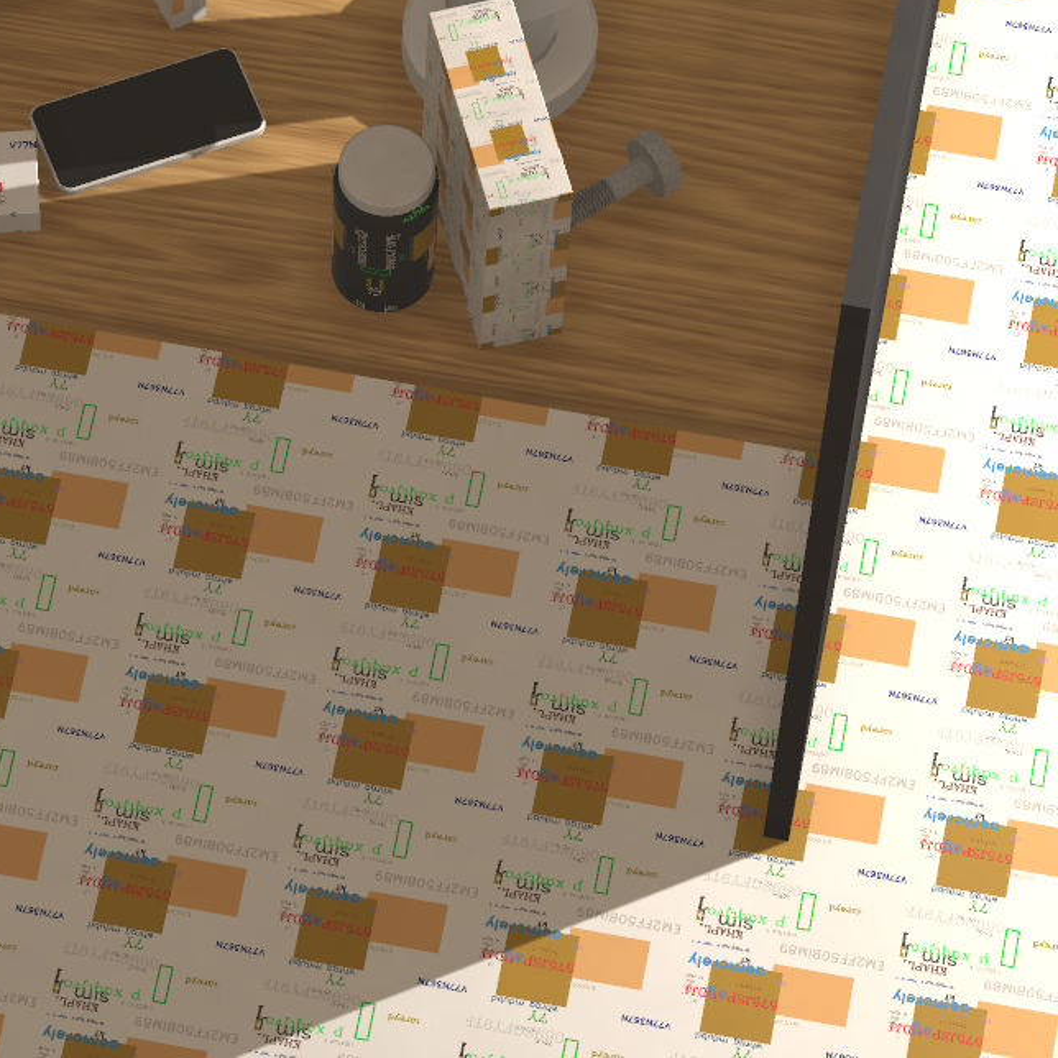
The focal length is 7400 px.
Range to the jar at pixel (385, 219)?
5.13 m
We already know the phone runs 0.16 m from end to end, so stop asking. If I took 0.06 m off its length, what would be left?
0.1 m
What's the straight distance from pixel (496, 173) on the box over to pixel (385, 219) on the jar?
0.1 m
